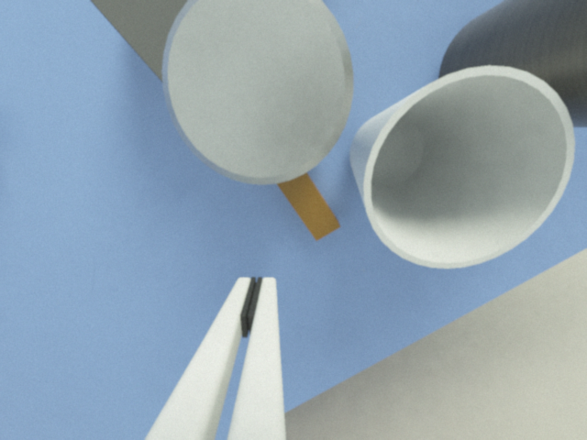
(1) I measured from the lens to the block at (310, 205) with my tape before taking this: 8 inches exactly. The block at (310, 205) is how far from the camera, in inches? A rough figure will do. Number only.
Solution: 8
